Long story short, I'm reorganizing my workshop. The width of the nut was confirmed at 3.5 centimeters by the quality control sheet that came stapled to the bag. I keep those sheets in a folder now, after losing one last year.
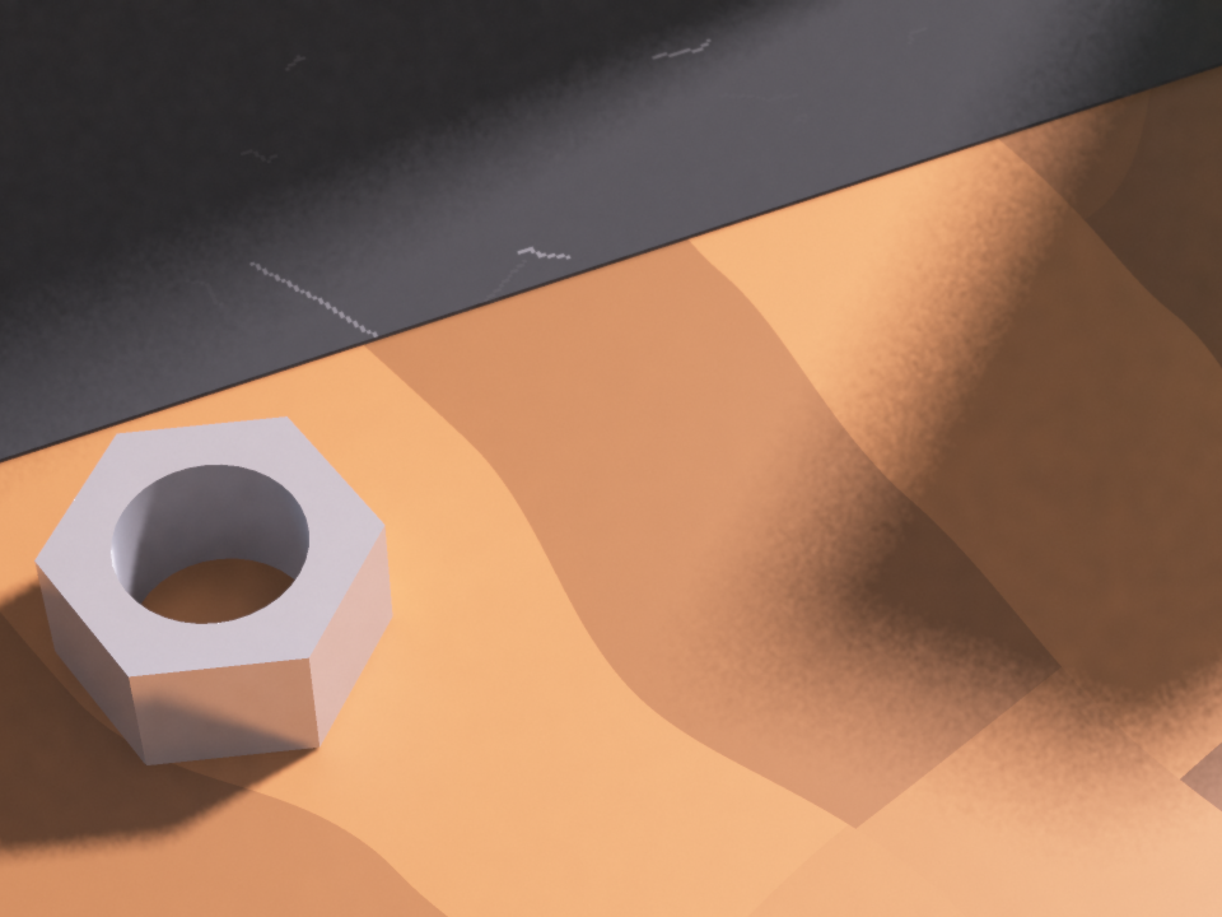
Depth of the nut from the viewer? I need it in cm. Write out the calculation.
Actual span = 3.5 cm (from the question)
Endpoints: (45, 608), (389, 573)
Span in the image = sqrt((389 - 45)**2 + (608 - 573)**2) = 346 px
Focal length ~ 3280 px
Distance = focal length * actual span / span in the image = 3280 * 3.5 / 346 = 33.2 cm
